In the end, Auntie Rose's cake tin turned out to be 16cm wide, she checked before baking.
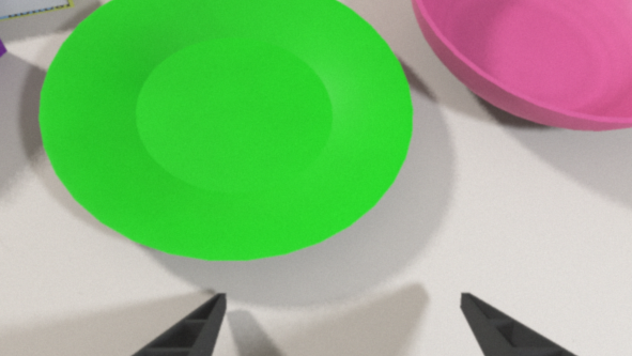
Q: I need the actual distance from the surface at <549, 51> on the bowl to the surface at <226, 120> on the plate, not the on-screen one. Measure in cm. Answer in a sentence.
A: Going straight from the surface at <549, 51> on the bowl to the surface at <226, 120> on the plate covers 19cm.
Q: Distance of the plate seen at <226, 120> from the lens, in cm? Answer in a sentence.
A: The z-distance from the camera to the plate seen at <226, 120> is 22cm.
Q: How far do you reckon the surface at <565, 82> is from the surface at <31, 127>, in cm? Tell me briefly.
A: Straight-line distance, the surface at <565, 82> to the surface at <31, 127>: 28cm.
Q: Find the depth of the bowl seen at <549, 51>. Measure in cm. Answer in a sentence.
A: Along the camera's viewing axis, the bowl seen at <549, 51> is 28cm out.
